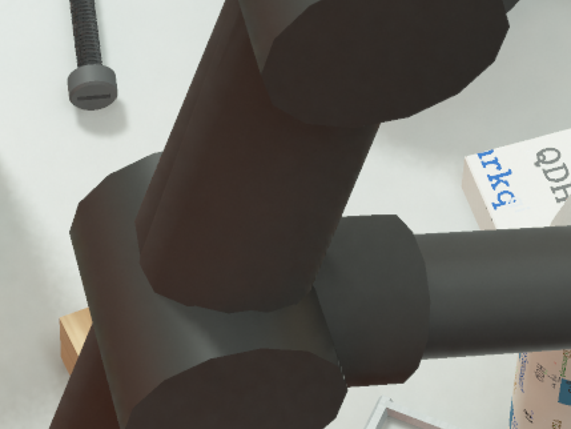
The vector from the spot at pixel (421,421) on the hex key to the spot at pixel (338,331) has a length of 0.42 m.
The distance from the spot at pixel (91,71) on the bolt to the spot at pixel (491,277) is 0.5 m.
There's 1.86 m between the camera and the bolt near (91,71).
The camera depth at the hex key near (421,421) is 1.78 m.
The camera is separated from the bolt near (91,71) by 1.86 m.
